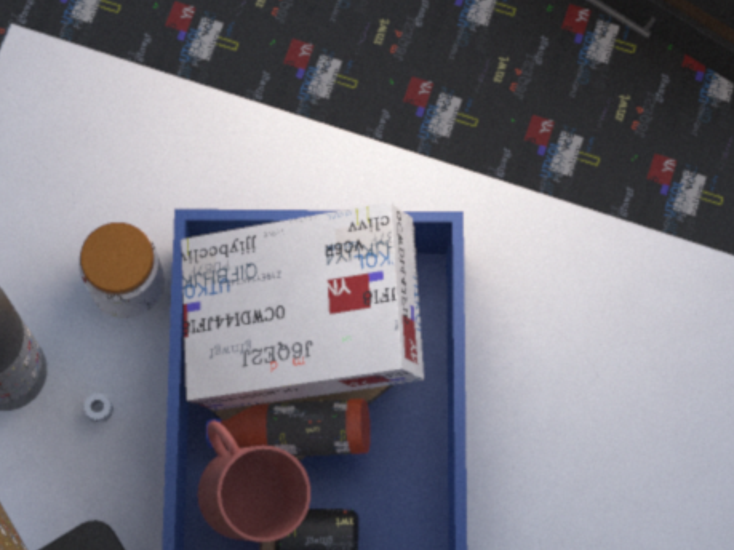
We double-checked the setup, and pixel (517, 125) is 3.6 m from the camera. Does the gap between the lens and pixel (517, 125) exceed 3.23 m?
yes
